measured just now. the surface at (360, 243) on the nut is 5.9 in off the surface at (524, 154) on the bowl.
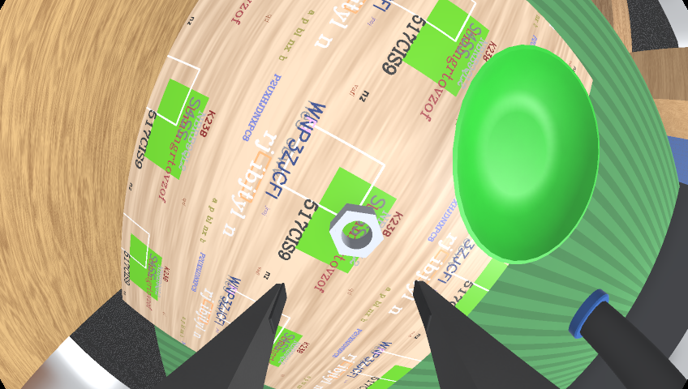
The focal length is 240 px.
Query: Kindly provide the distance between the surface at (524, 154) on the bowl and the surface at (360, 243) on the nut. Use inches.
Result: 5.9 in.
